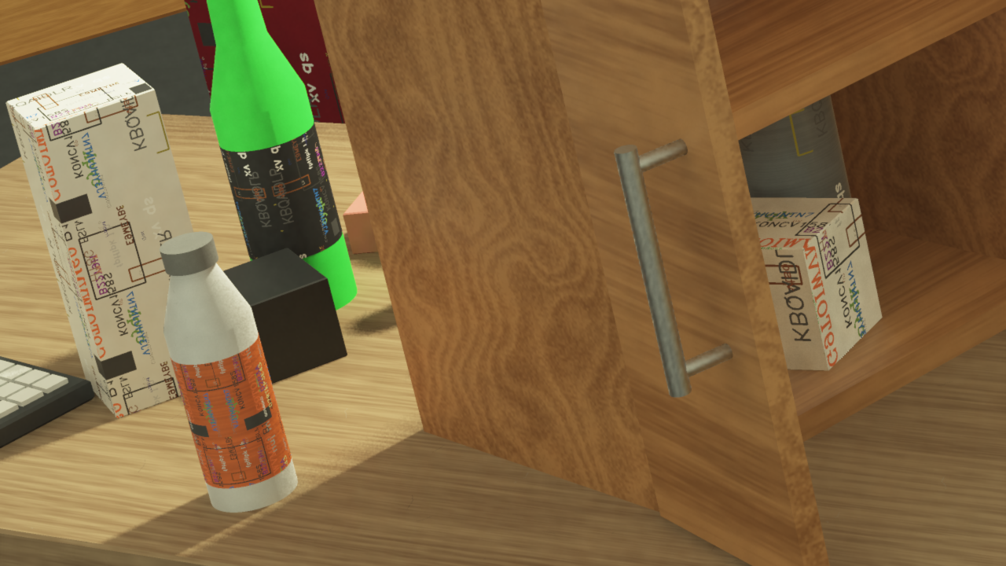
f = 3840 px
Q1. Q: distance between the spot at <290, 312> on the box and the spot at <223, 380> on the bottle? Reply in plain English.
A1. Roughly 0.19 m.

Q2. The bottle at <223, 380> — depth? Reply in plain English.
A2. About 2.1 m from the camera.

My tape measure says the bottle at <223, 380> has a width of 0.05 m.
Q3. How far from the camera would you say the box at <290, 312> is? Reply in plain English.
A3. Depth: 2.31 m.

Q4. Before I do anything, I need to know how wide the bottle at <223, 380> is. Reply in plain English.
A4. 0.05 m wide.

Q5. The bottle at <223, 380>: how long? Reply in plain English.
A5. 0.16 m.

